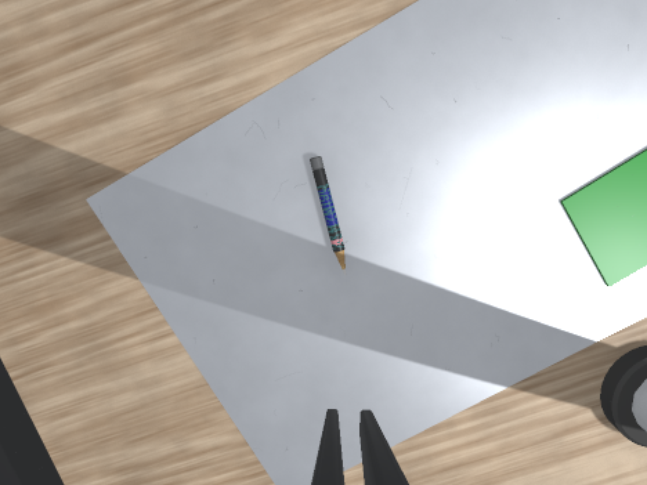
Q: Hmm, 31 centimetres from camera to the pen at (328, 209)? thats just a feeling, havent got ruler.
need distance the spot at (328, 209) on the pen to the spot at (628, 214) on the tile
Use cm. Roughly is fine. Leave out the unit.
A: 25
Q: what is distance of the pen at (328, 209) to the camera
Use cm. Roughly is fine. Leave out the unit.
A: 40
